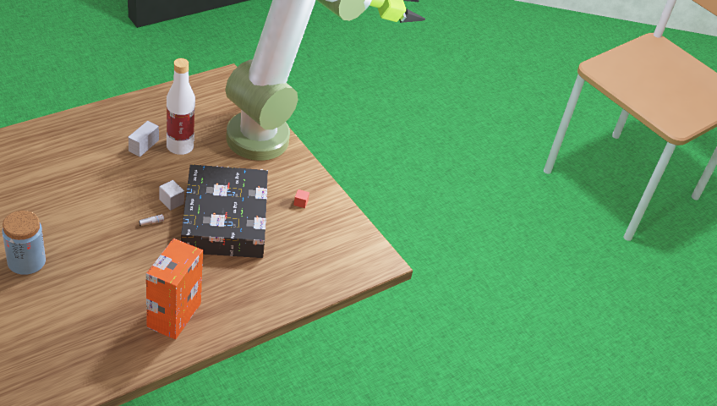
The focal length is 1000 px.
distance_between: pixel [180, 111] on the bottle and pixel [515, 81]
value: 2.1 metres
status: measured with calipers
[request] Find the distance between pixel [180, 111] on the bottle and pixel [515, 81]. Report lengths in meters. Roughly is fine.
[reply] 2.1
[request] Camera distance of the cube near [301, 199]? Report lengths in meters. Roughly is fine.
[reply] 2.2
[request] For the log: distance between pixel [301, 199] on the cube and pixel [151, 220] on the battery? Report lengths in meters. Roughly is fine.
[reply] 0.3
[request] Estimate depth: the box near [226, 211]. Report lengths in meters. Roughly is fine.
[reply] 2.1
